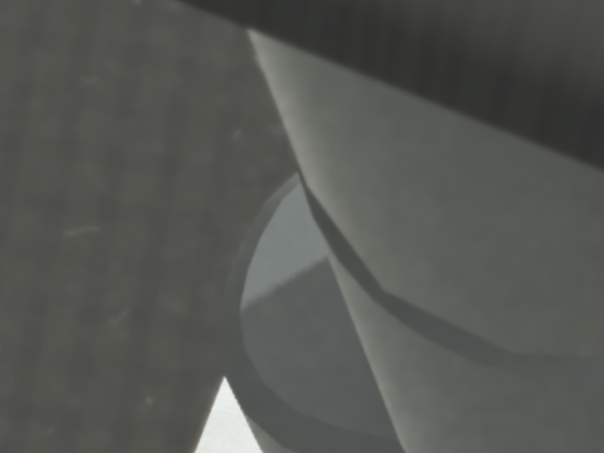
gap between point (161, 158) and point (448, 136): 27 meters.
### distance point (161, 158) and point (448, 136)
About 1.08 meters, going by the photo. Is 27 meters a typo?

